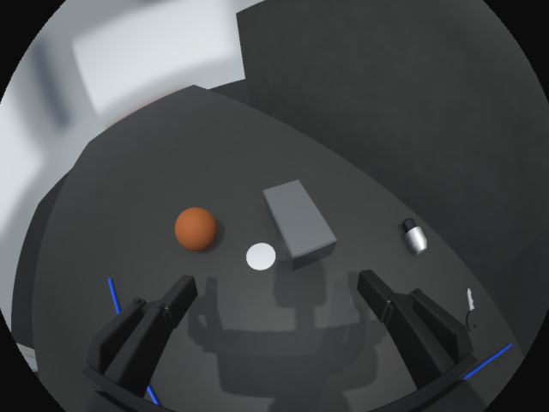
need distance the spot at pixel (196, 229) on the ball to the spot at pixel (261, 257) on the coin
2.3 inches
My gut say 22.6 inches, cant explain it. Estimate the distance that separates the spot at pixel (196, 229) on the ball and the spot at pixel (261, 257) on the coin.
2.3 inches
